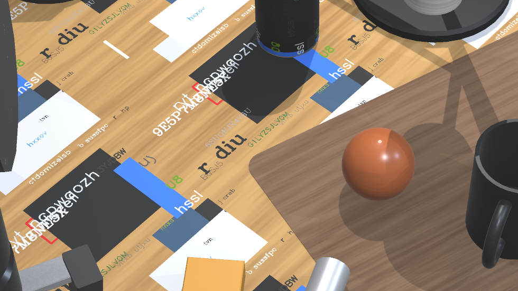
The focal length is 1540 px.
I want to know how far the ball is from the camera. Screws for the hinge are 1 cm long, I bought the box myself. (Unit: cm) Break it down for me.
Actual size ≈ 5.5 cm
Endpoints: (350, 186), (406, 141)
Size in the image = √((406 - 350)² + (186 - 141)²) = 72 px
Distance from the camera = focal length · actual size / size in the image = 1540 · 5.5 / 72 = 117.6 cm
